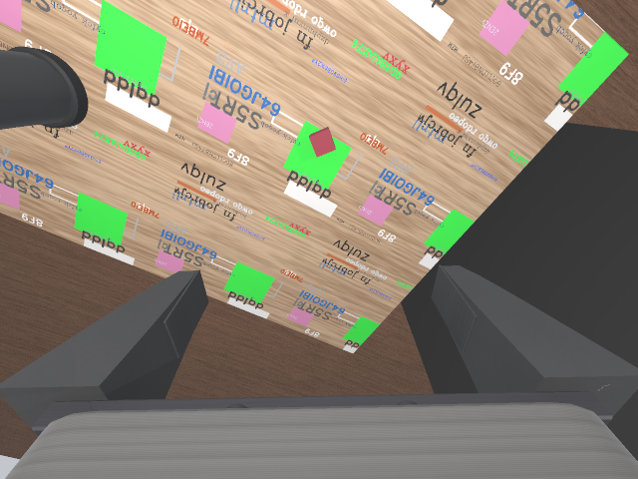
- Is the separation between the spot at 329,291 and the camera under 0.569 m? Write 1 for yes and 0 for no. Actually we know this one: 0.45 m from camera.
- 1
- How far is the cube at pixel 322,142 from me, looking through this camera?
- 0.313 m
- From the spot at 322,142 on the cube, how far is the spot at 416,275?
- 0.258 m
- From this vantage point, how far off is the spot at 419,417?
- 0.043 m
